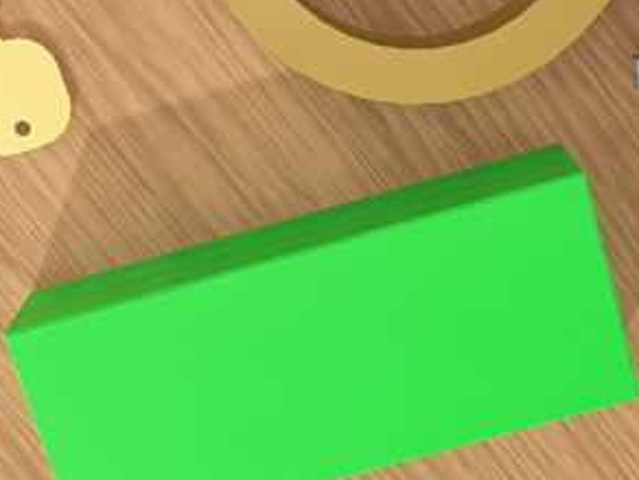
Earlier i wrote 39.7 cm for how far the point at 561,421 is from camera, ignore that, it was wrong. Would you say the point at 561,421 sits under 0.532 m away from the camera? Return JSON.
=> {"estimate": true}
